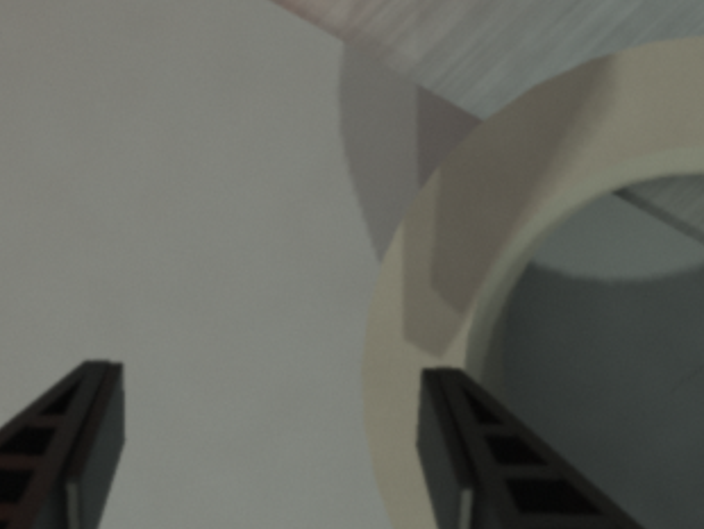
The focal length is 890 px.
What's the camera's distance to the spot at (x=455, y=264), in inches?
Approximately 5.9 inches.
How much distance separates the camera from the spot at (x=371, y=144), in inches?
Approximately 8 inches.
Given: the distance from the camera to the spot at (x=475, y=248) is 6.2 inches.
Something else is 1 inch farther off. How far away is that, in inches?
7.2 inches.
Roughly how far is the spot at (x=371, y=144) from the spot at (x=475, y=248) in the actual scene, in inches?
Approximately 2.6 inches.
